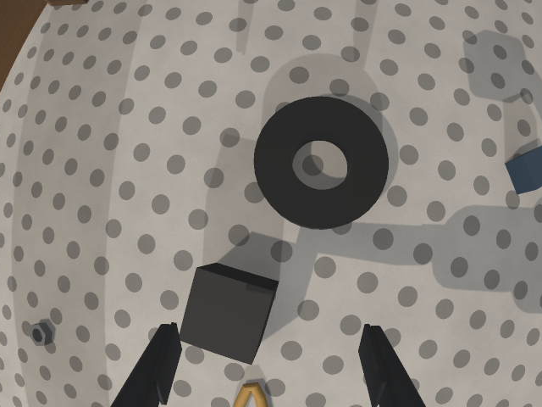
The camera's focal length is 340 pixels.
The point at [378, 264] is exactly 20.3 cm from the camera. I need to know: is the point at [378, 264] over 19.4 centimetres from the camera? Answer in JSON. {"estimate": true}
